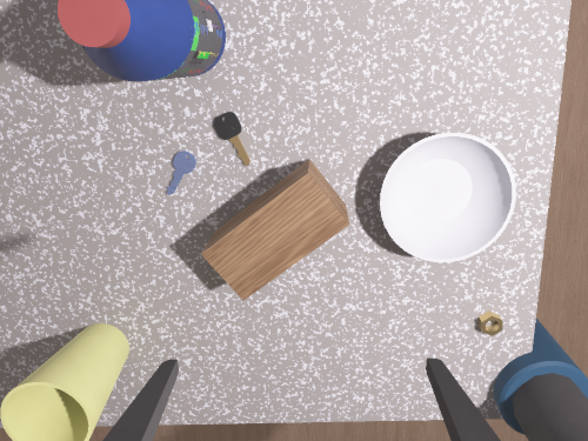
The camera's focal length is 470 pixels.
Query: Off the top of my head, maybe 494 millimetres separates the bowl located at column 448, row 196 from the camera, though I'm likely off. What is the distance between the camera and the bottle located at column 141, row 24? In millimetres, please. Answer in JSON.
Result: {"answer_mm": 251}
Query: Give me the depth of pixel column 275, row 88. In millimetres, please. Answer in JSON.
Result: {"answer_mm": 400}
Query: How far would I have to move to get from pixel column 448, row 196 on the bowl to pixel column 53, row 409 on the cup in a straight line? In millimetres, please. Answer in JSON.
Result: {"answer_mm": 400}
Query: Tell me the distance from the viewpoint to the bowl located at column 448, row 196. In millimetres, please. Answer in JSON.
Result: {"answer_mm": 417}
